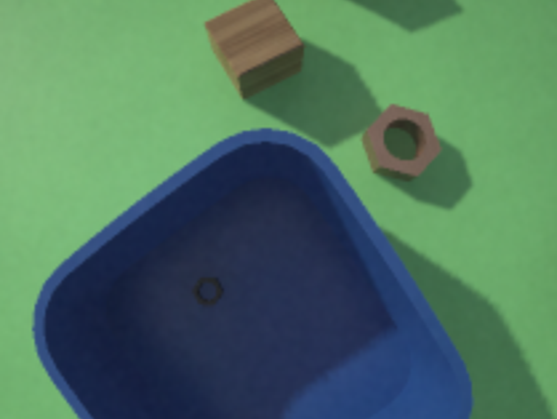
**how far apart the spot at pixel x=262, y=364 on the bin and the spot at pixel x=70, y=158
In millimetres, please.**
146 mm

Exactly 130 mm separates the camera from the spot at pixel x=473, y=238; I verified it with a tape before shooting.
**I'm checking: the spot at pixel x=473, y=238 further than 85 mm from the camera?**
yep

